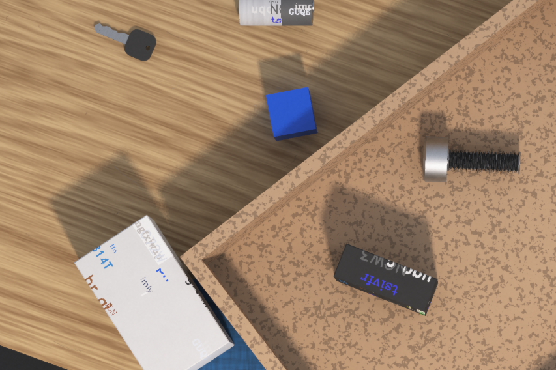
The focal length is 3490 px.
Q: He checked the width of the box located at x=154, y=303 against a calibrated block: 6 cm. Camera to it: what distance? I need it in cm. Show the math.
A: Actual size ≈ 6.0 cm (your figure)
Edge pixels: (116, 328), (191, 279)
Size in the image = sqrt((191 - 116)^2 + (328 - 279)^2) = 90 px
Depth = focal length * actual size / size in the image = 3490 * 6.0 / 90 = 232.7 cm
